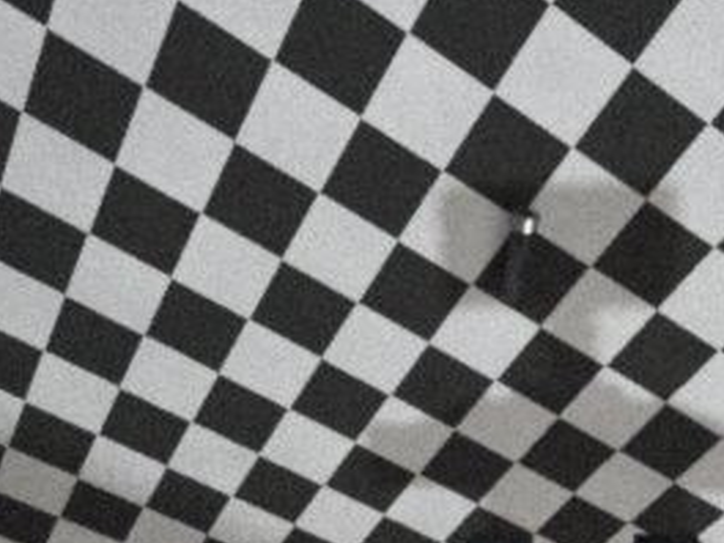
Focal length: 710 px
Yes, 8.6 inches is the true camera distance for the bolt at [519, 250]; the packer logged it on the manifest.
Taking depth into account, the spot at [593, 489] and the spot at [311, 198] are 6.1 inches apart.
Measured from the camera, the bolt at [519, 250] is 8.6 inches away.
